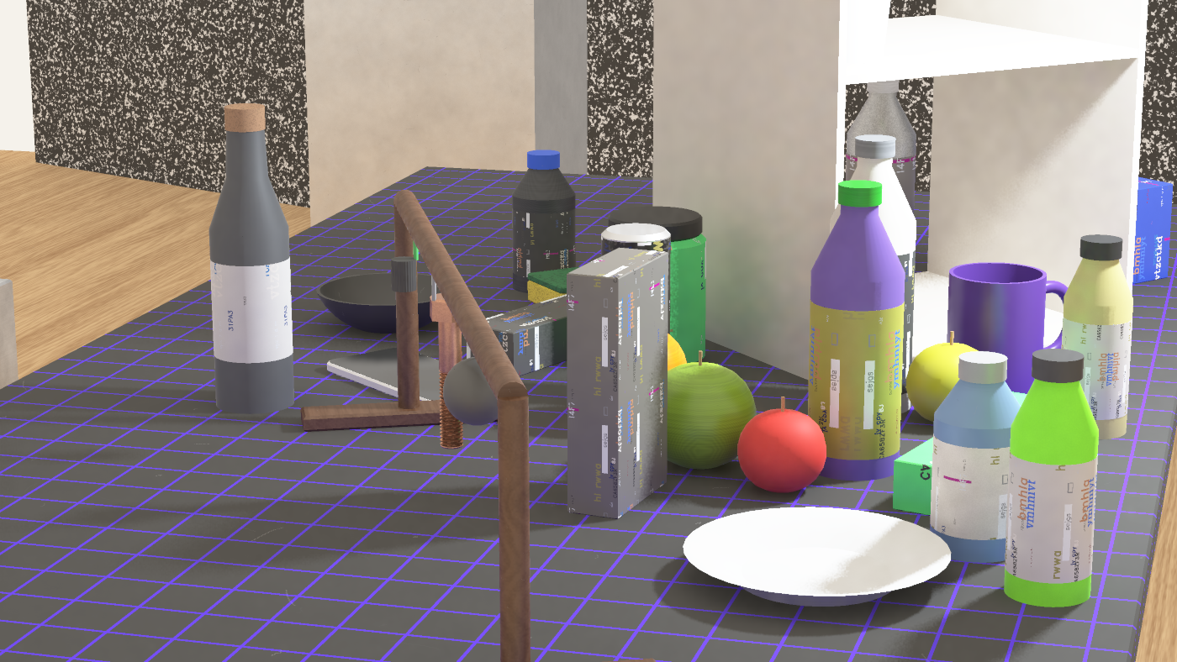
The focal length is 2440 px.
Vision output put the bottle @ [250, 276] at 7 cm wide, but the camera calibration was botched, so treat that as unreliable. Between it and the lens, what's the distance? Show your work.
Real size ≈ 5.9 cm
Edge pixels: (210, 260), (289, 257)
Apparent size = √((289 − 210)² + (260 − 257)²) = 79 px
Distance = focal length × real size ÷ apparent size = 2440 × 5.9 ÷ 79 = 182.2 cm
